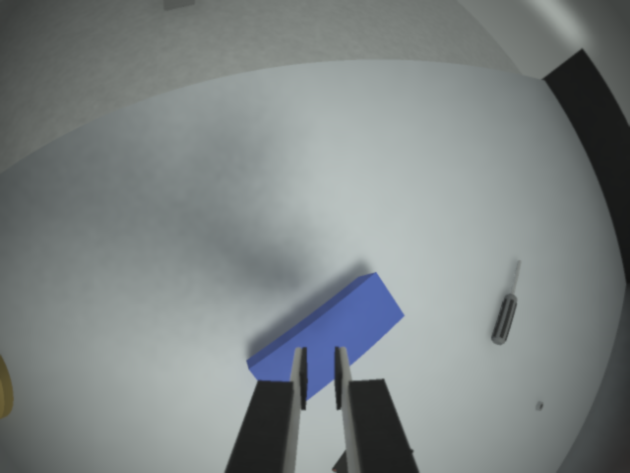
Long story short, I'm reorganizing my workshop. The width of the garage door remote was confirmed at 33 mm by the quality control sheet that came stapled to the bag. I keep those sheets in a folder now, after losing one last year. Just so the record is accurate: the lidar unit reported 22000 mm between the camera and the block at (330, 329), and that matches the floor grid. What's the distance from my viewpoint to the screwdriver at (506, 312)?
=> 296 mm
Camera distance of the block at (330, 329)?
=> 22000 mm can't be right. It looks like about 207 mm.
